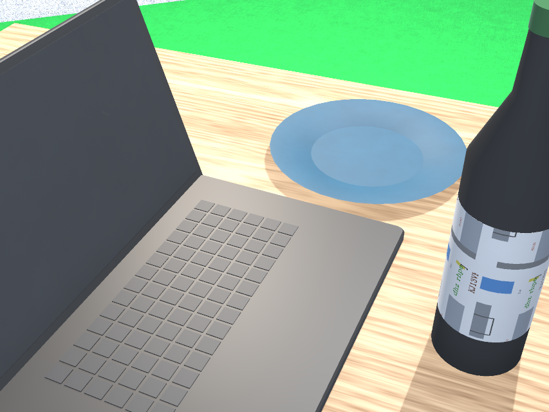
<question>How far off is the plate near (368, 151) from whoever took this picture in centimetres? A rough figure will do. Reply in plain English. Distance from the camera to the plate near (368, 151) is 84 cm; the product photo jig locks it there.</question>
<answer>The camera sees the plate near (368, 151) at a depth of 84 cm.</answer>
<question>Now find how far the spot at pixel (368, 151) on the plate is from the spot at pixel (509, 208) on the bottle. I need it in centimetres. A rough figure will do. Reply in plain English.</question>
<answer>Measured in 3D, the distance from the spot at pixel (509, 208) on the bottle to the spot at pixel (368, 151) on the plate is 36 cm.</answer>
